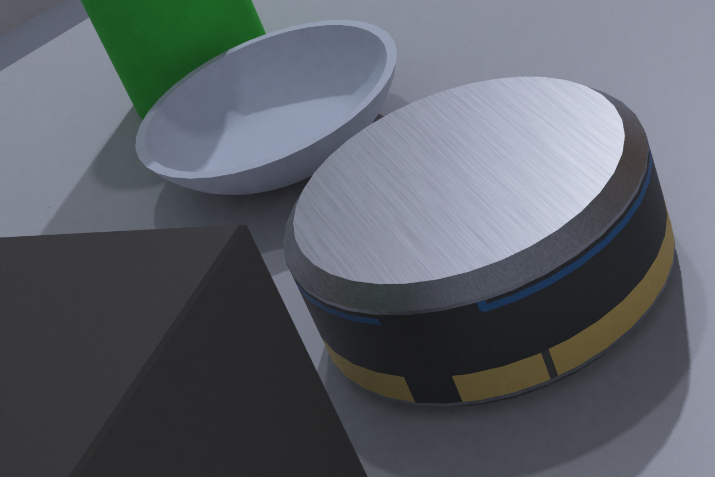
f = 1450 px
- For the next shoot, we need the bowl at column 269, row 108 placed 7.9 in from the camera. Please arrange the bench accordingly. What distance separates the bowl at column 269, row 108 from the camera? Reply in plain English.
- The camera is separated from the bowl at column 269, row 108 by 17.7 in.
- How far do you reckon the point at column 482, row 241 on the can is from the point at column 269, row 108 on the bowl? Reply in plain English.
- Straight-line distance, the point at column 482, row 241 on the can to the point at column 269, row 108 on the bowl: 6.5 in.
